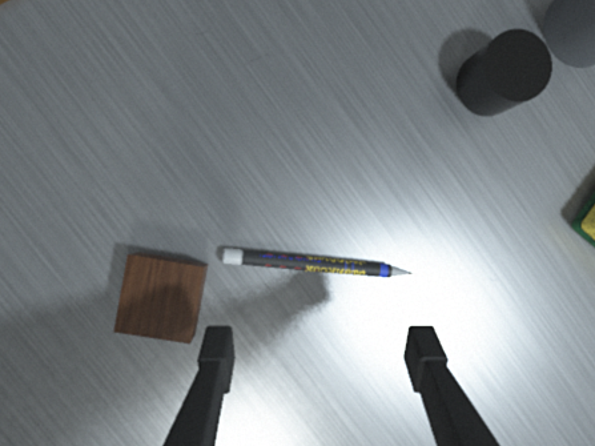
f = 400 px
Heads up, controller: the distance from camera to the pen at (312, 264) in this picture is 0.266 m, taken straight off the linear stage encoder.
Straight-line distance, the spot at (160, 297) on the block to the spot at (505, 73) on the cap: 0.253 m.
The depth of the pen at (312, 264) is 0.266 m.
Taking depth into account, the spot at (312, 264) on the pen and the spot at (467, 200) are 0.121 m apart.
